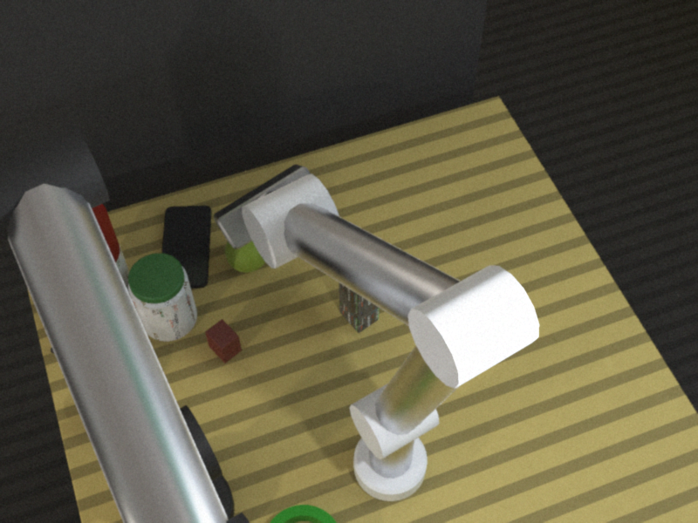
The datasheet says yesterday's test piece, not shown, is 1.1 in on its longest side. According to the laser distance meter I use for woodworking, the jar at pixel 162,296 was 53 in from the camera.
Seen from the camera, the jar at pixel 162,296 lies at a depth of 53 in.
